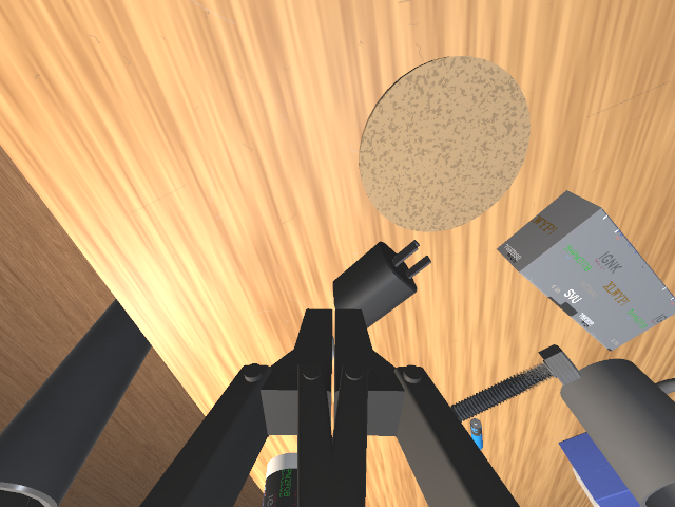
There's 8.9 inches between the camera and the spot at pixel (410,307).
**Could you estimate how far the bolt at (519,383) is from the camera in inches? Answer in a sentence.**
The camera is separated from the bolt at (519,383) by 10.1 inches.

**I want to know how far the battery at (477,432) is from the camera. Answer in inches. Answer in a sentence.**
Measured from the camera, the battery at (477,432) is 12 inches away.

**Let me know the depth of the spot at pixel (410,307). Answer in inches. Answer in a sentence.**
Along the camera's viewing axis, the spot at pixel (410,307) is 8.9 inches out.

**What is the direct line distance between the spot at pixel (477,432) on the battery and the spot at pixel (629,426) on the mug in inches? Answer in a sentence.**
The segment joining the spot at pixel (477,432) on the battery and the spot at pixel (629,426) on the mug has a length of 4.7 inches.

